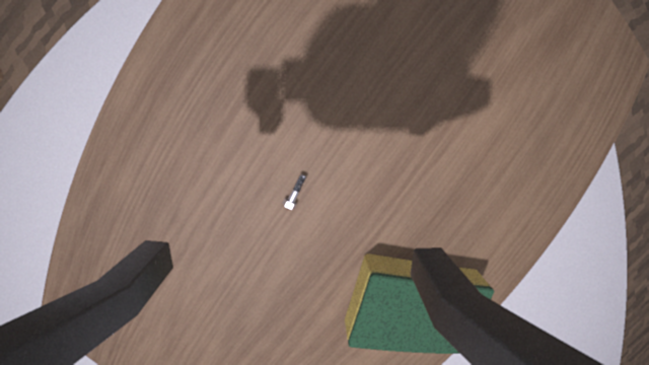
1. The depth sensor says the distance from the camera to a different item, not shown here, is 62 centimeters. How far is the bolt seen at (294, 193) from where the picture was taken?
around 21 centimeters
